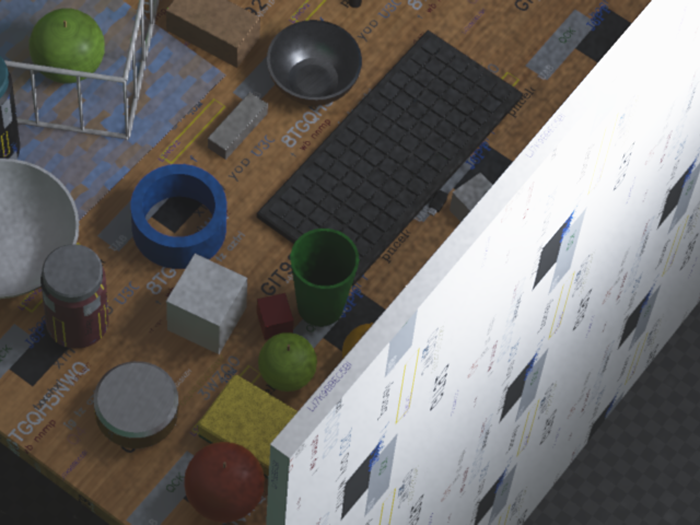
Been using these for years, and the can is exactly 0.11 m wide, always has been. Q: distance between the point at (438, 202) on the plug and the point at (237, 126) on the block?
approximately 0.3 m
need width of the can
0.11 m
